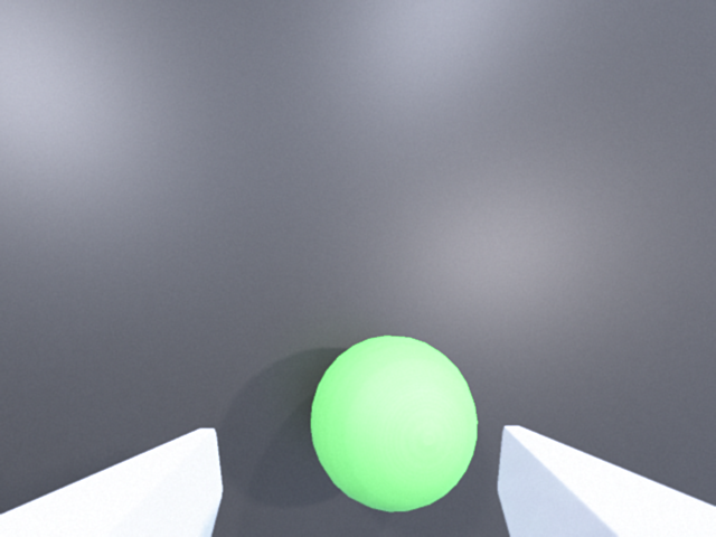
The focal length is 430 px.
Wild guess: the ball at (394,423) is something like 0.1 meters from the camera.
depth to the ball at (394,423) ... 0.143 meters
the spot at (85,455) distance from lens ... 0.171 meters
